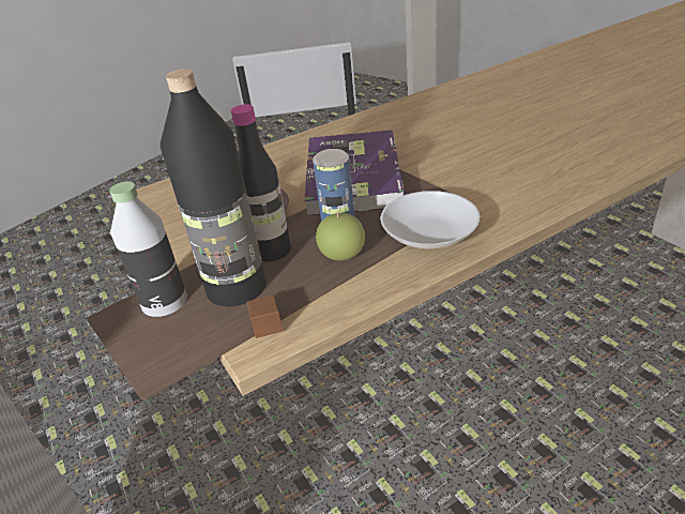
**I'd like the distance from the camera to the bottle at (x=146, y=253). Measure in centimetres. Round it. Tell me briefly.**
Estimated at 73cm.

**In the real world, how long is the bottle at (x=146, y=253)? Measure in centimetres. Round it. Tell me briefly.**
Around 19cm, longest side.

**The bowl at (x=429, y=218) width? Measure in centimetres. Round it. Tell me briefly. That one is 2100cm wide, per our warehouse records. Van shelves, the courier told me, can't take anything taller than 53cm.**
About 15cm, going by the photo. Is 2100cm a typo?

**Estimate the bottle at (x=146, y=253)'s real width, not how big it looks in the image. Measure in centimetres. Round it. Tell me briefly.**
I'd say 6cm.

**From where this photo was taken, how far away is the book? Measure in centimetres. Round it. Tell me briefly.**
101cm.

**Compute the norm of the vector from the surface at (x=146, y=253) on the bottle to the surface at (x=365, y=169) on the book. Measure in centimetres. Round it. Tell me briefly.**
Approximately 43cm.

